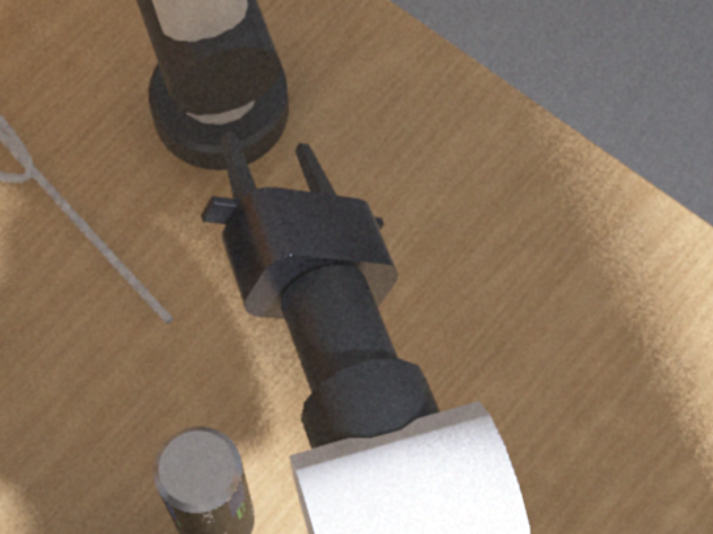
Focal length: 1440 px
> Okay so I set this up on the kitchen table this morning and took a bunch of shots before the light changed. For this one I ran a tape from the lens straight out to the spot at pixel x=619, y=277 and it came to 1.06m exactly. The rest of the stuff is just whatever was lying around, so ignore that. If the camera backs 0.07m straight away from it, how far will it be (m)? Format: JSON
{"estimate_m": 1.13}
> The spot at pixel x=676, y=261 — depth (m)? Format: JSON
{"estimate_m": 1.07}
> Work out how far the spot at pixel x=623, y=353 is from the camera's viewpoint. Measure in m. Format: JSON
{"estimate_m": 1.04}
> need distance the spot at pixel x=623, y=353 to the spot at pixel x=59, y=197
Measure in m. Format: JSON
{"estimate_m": 0.43}
